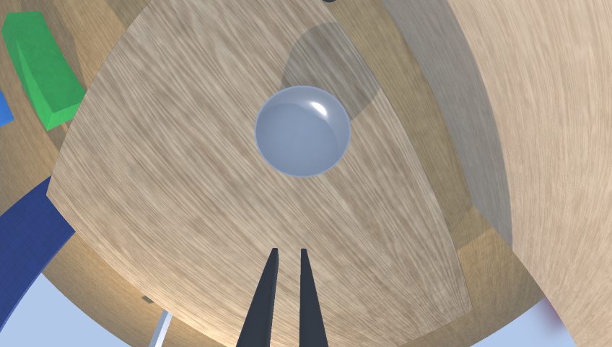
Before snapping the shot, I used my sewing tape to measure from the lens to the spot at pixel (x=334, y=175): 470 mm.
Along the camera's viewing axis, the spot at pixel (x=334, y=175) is 470 mm out.
